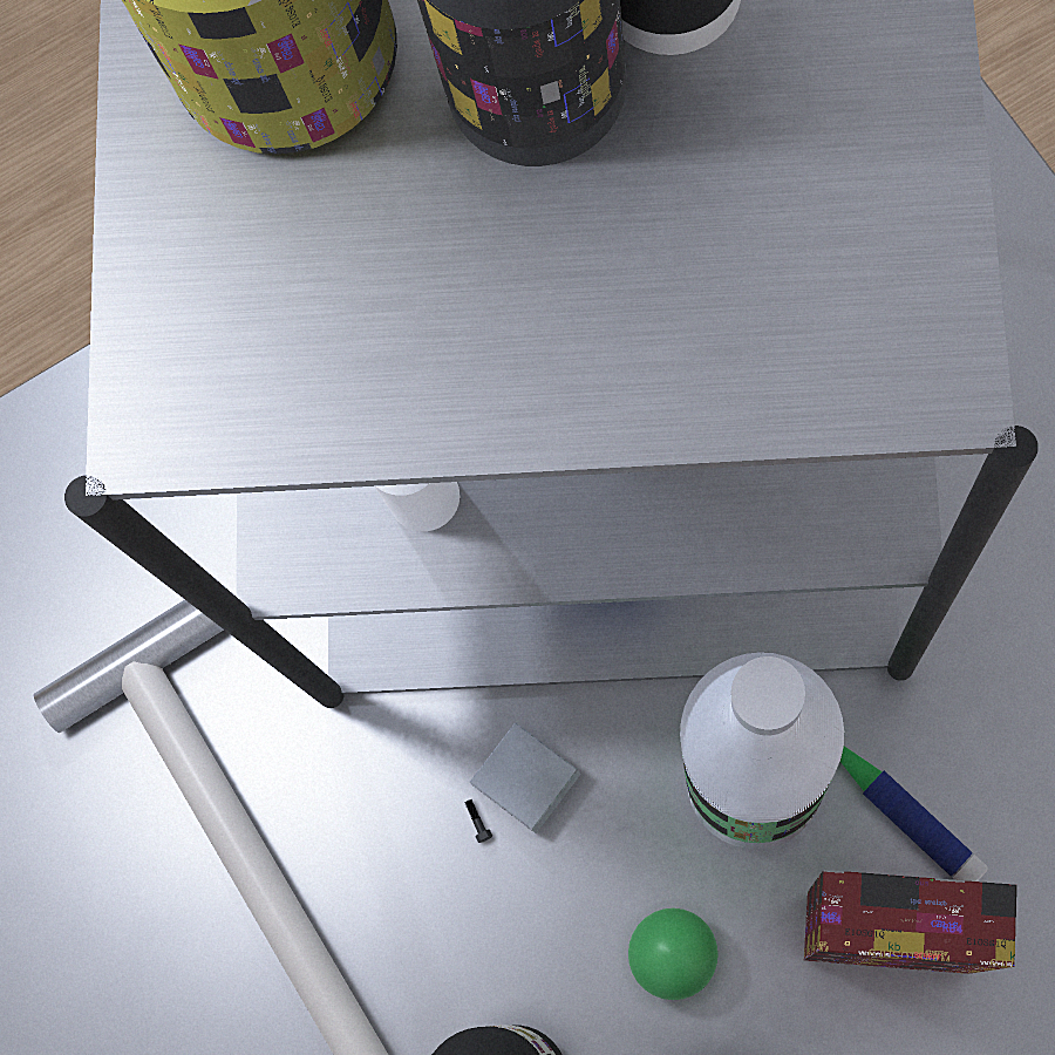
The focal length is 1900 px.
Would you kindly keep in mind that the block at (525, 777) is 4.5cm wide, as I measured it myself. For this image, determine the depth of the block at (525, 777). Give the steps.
Actual size = 4.5 cm (your figure)
Opposite edges: (493, 753), (558, 802)
Apparent size = √((558 − 493)² + (802 − 753)²) = 81 px
Distance = focal length × actual size ÷ apparent size = 1900 × 4.5 ÷ 81 = 105.6 cm
